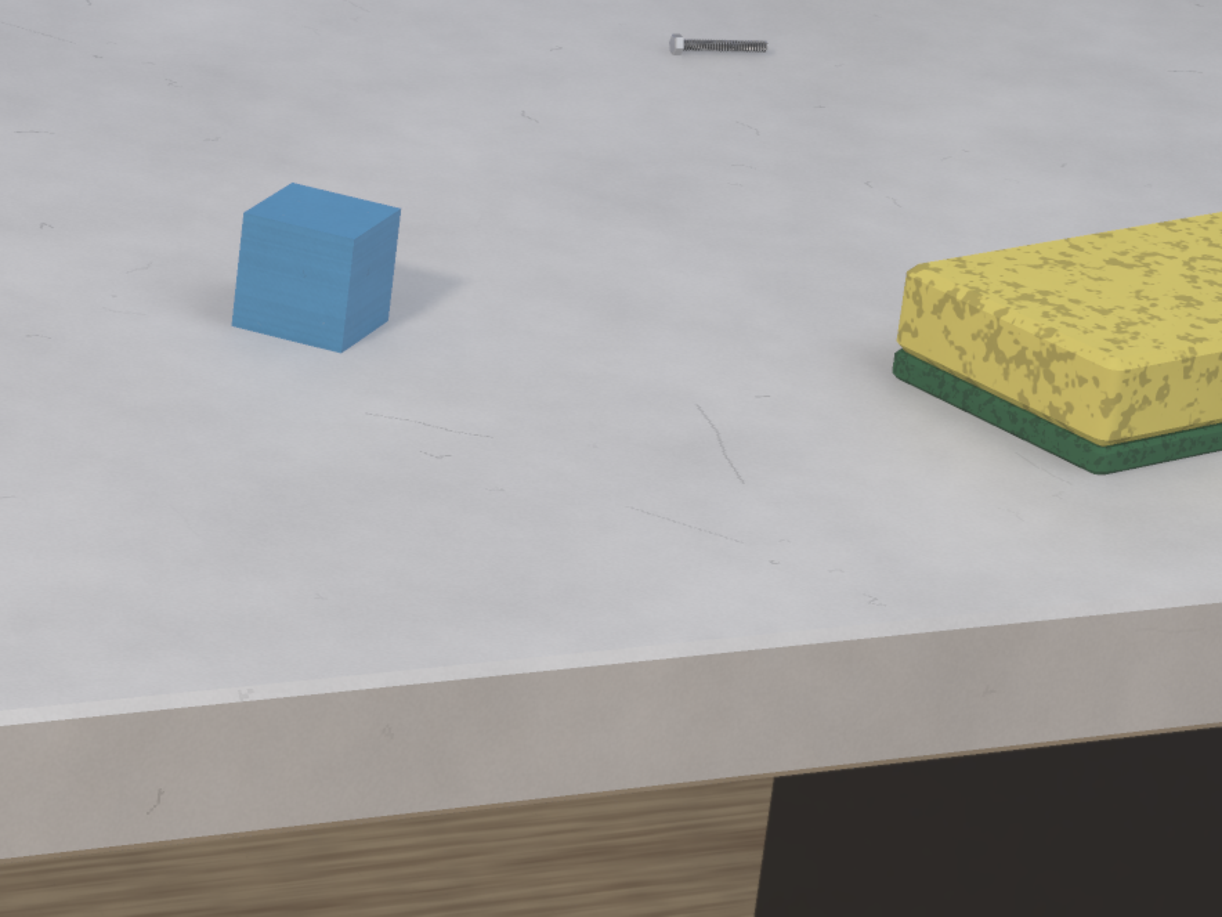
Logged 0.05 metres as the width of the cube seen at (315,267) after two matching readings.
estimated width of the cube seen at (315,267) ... 0.05 metres
